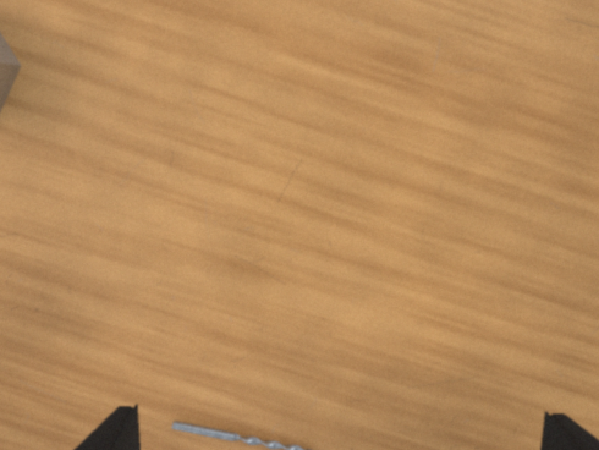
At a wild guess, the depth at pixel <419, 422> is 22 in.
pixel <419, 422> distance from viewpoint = 7 in
